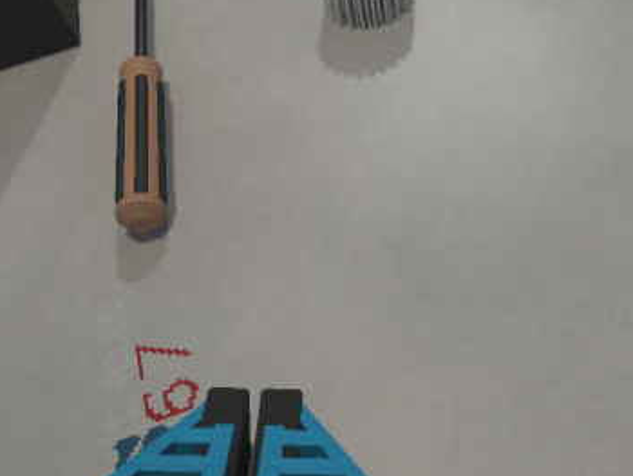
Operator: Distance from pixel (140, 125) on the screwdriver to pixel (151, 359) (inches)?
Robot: A straight line from pixel (140, 125) on the screwdriver to pixel (151, 359) would be 2.1 inches long.
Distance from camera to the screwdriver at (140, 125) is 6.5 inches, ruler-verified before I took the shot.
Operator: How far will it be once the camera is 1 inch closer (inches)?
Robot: Going by the figure you gave, it's 5.5 inches.
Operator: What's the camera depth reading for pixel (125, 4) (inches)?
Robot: Along the camera's viewing axis, pixel (125, 4) is 8.3 inches out.
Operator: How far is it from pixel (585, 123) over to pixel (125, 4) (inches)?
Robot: In the real scene, pixel (585, 123) and pixel (125, 4) are separated by 5.3 inches, point to point.
